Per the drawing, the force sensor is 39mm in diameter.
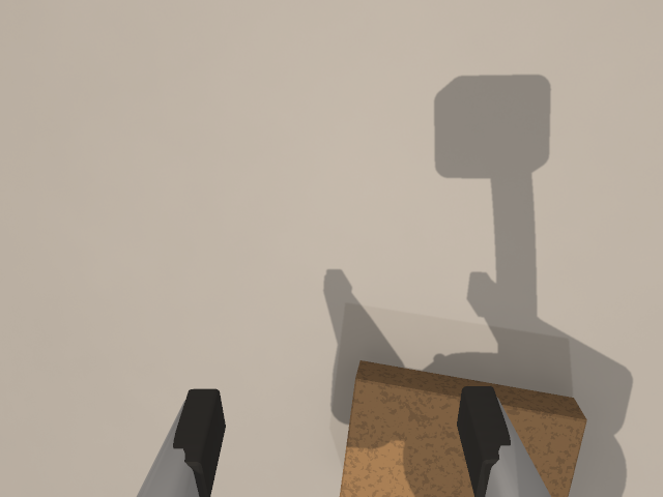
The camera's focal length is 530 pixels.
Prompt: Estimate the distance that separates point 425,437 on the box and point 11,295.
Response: 214mm

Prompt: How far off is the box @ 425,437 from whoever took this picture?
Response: 225mm

